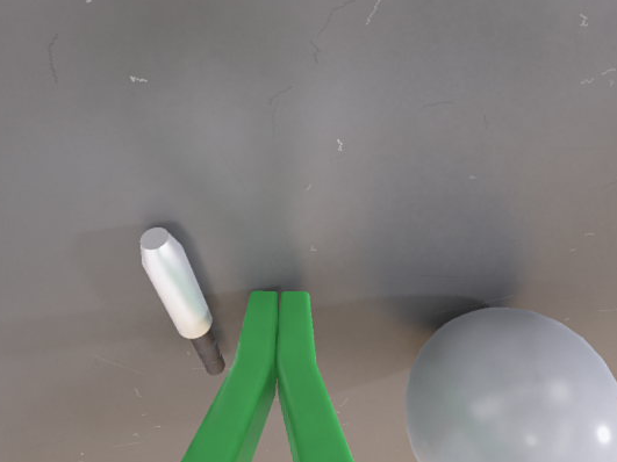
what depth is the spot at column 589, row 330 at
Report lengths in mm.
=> 220
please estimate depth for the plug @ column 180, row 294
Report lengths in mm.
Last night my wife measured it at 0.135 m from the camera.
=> 135
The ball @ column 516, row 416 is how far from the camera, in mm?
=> 147
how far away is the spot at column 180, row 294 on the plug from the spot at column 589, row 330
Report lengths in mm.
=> 178
